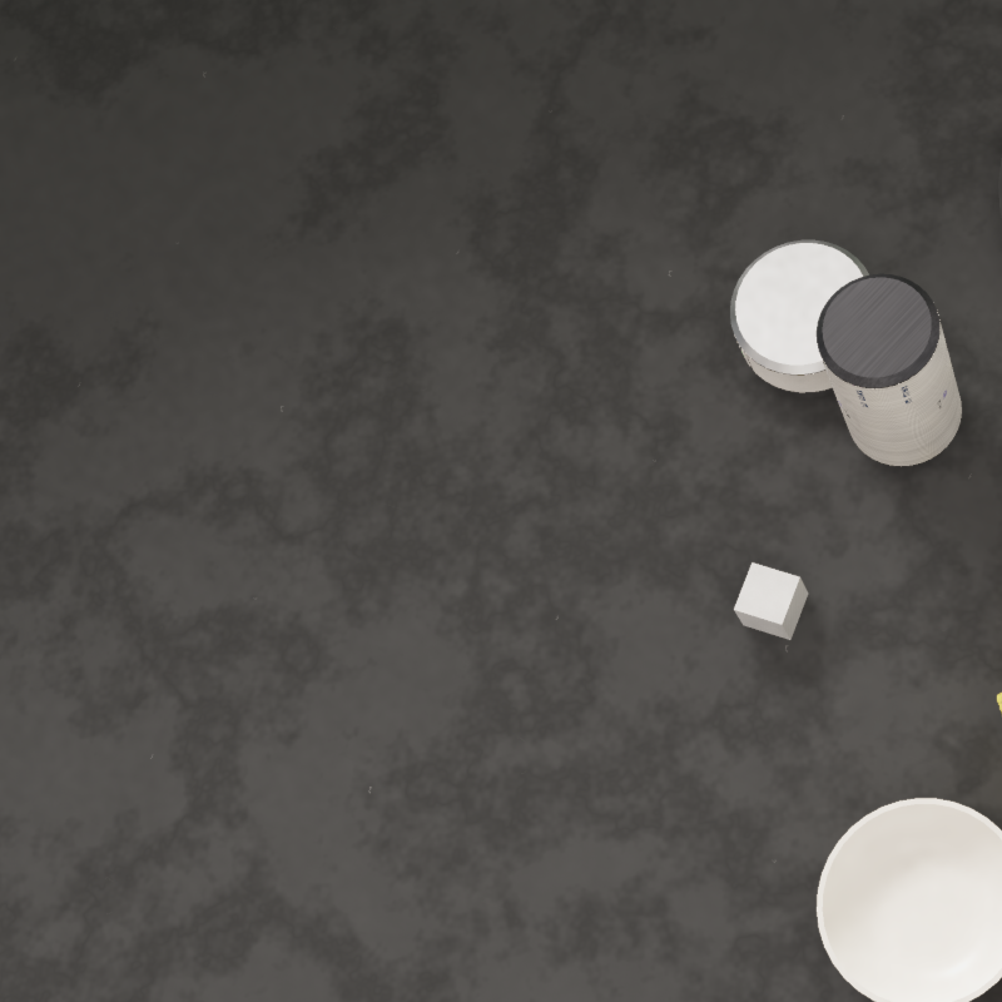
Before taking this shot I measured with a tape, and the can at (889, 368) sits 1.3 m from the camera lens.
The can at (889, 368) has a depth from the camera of 1.3 m.
